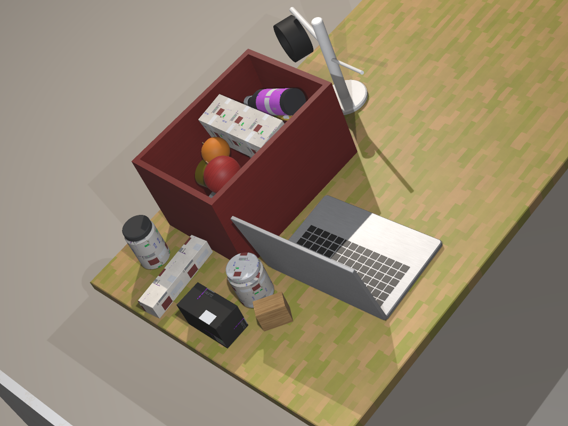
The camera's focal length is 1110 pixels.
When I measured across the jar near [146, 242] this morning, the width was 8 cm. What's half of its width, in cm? Going by the figure you gave, it's 4 cm.
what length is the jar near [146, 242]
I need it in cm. The true length of the jar near [146, 242], not its pixel size, is 15 cm.
